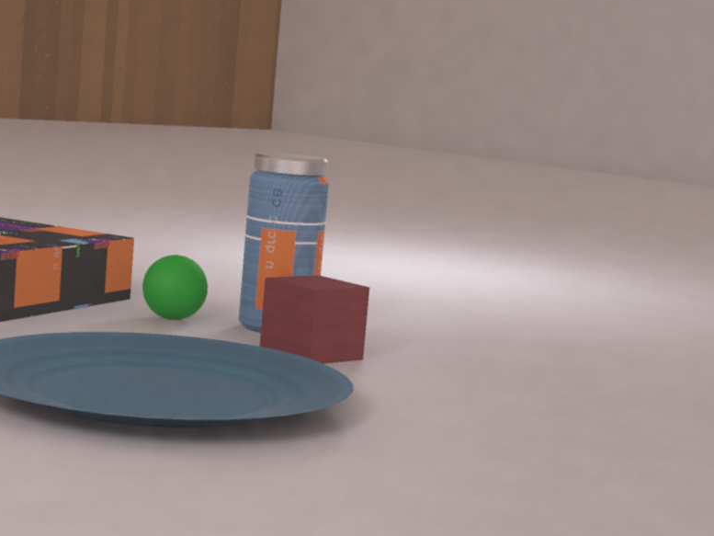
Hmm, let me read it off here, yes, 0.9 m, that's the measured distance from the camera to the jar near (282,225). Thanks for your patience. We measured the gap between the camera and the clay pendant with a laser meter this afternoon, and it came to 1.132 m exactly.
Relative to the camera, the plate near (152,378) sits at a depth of 0.745 m.
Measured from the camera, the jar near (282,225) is 0.9 m away.
